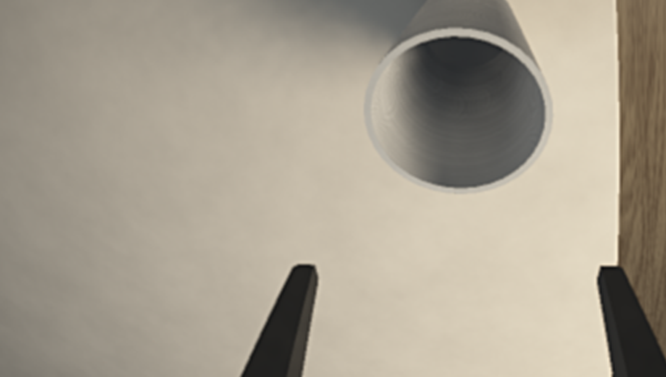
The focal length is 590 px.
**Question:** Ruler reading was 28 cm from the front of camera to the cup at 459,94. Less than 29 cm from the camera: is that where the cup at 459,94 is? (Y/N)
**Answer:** Y.

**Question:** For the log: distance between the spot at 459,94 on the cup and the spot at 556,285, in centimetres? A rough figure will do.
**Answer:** 18 cm.

